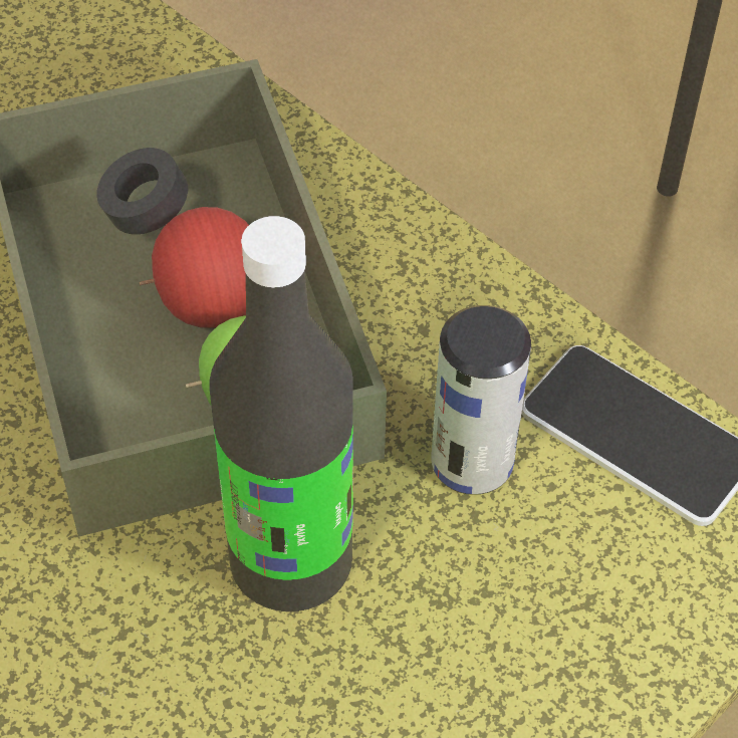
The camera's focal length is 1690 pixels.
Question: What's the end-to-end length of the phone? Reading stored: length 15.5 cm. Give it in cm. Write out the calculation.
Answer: Physical span ≈ 15.5 cm (from the question)
So the length is 15.5 cm.
